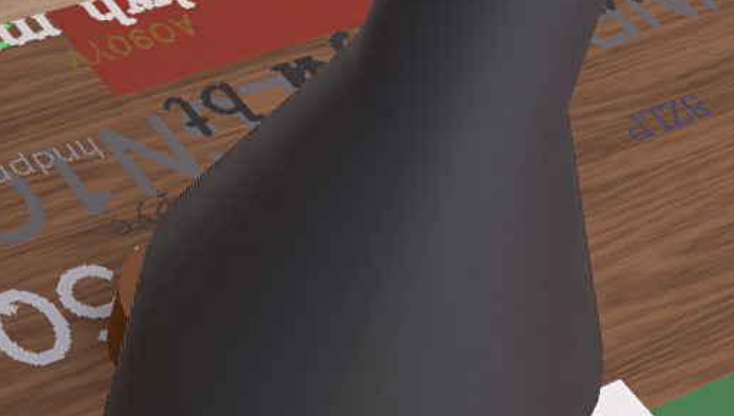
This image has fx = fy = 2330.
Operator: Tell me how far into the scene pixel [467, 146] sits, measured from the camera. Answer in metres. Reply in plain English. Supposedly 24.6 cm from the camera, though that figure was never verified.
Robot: I'd say 0.325 meters.
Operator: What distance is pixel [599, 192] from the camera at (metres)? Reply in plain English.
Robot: Roughly 0.691 meters.
